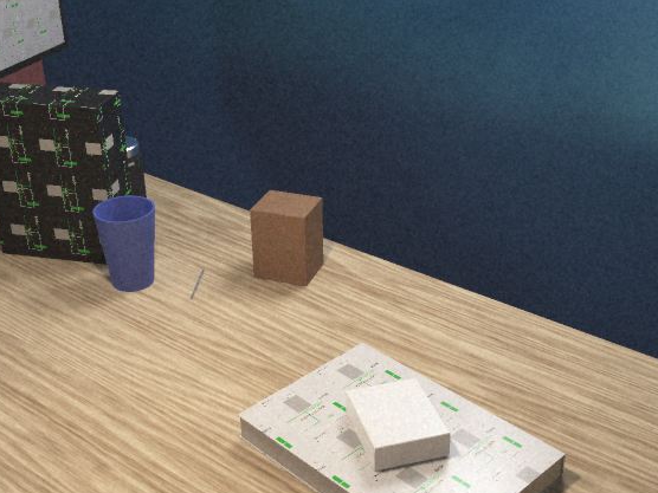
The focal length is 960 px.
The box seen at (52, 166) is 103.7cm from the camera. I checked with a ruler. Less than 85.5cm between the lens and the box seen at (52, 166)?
no
